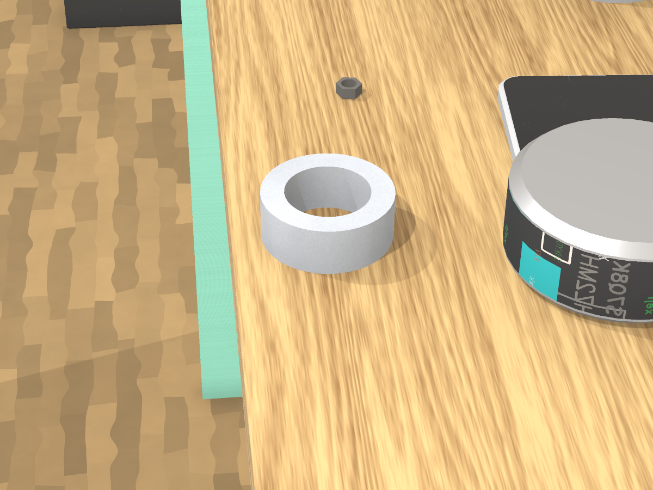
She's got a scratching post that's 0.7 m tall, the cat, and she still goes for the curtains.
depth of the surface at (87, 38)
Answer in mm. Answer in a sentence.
The z-distance from the camera to the surface at (87, 38) is 2553 millimetres.
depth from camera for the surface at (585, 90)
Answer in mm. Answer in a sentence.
Relative to the camera, the surface at (585, 90) sits at a depth of 618 millimetres.
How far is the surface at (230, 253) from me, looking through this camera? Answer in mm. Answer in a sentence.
The distance between the lens and the surface at (230, 253) is 568 millimetres.
